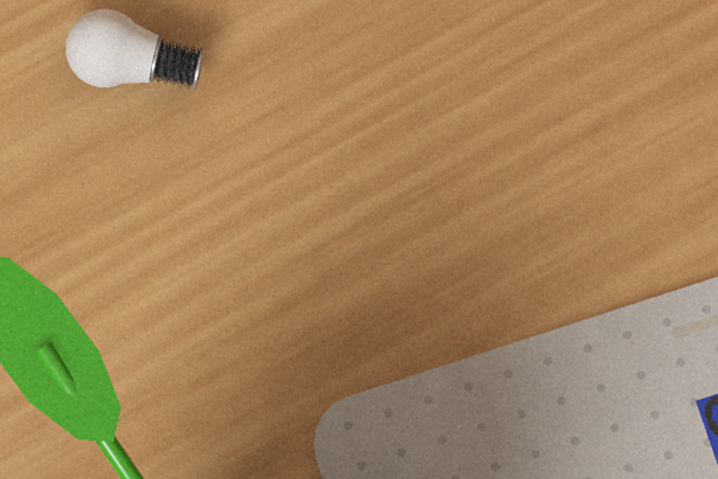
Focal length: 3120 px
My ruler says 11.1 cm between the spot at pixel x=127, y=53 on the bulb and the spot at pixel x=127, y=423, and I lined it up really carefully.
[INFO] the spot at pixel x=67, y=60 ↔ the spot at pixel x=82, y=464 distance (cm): 12.1
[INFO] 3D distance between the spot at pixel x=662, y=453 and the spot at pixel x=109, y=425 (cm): 24.7
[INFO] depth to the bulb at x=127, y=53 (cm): 92.8
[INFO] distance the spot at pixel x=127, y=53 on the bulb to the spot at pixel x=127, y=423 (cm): 11.1
